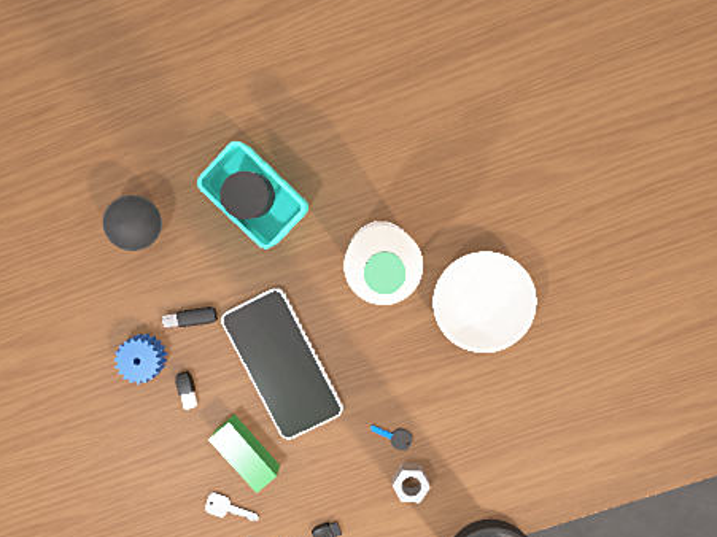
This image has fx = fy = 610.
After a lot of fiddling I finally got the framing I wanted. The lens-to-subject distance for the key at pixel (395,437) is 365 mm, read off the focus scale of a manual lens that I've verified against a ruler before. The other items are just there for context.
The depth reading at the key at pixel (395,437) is 365 mm.
